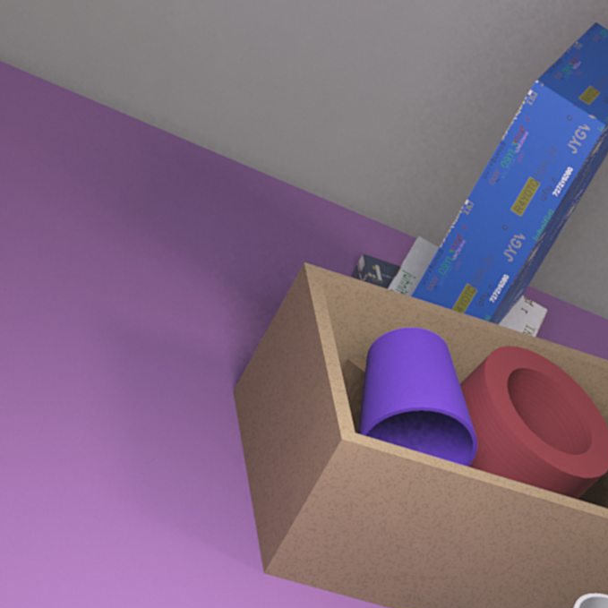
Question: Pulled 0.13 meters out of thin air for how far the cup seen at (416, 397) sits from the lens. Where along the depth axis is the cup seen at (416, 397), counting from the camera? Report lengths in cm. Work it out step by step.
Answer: Actual span ~ 6.9 cm
Edge pixels: (364, 388), (464, 399)
Apparent span = sqrt((464 - 364)**2 + (399 - 388)**2) = 101 px
Focal length ~ 2970 px
Distance = focal length * actual span / apparent span = 2970 * 6.9 / 101 = 202.9 cm
